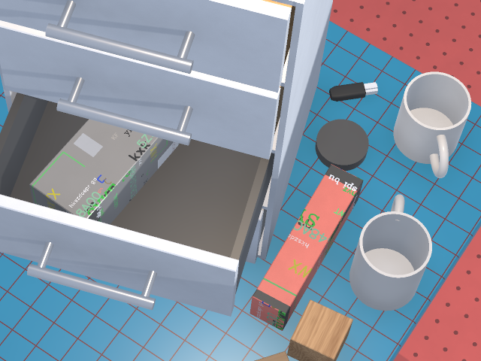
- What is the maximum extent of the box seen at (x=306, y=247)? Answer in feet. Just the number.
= 0.6
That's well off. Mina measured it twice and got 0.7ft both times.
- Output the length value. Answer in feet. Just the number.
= 0.7
